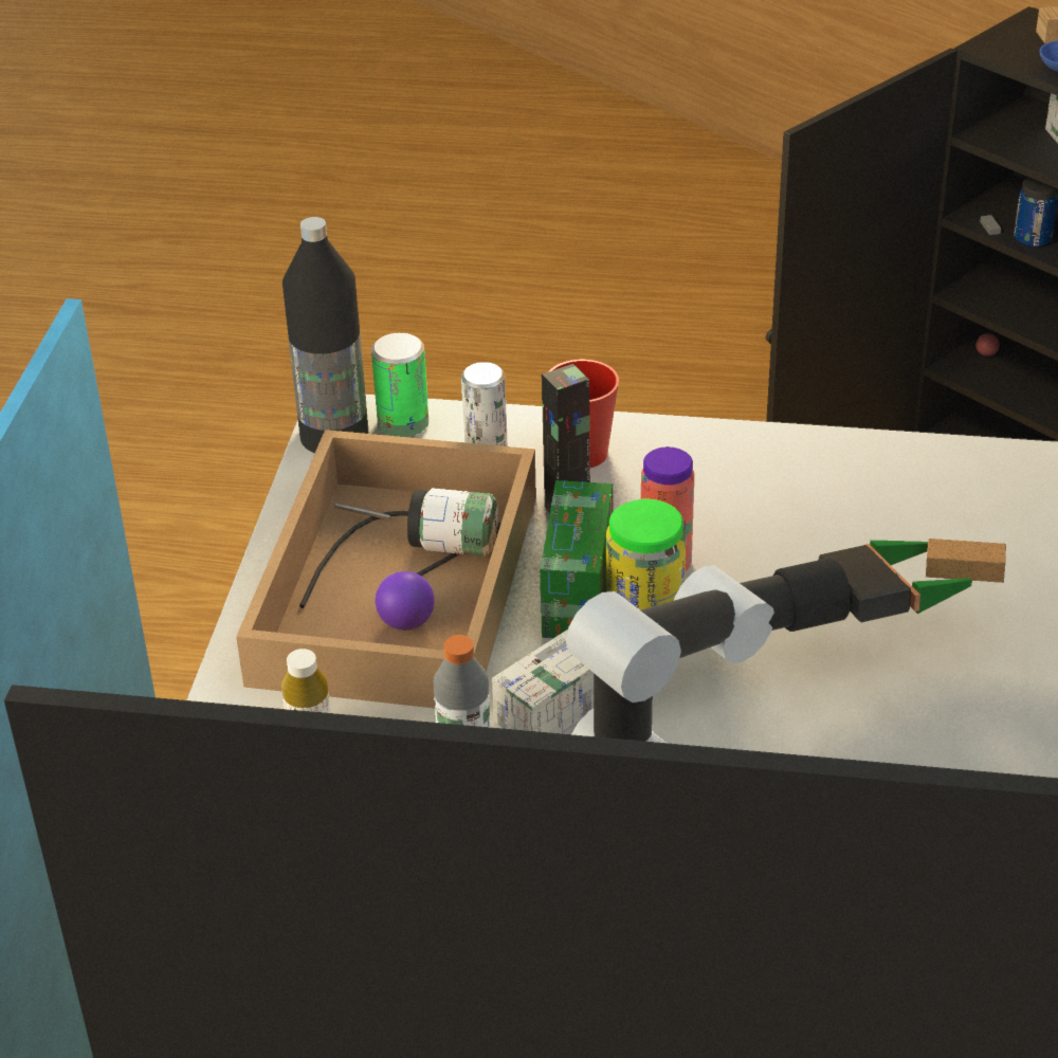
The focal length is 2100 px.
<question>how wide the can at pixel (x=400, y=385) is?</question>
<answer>approximately 0.06 metres</answer>
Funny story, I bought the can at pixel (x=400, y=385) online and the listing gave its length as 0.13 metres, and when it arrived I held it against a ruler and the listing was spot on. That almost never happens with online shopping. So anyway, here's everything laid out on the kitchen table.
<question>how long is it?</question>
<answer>0.13 metres</answer>
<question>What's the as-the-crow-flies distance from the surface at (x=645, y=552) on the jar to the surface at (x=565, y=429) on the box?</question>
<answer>approximately 0.23 metres</answer>
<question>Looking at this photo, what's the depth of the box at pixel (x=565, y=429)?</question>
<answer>approximately 2.41 metres</answer>
